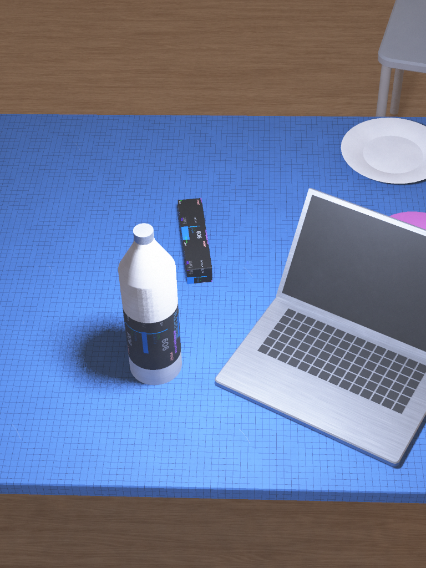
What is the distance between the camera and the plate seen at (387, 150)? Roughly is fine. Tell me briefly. The depth of the plate seen at (387, 150) is 2.1 m.
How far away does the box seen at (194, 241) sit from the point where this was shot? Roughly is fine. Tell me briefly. In camera coordinates, the box seen at (194, 241) has a depth of 1.9 m.
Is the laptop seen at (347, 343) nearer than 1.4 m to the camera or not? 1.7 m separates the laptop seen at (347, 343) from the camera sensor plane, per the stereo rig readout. Nope
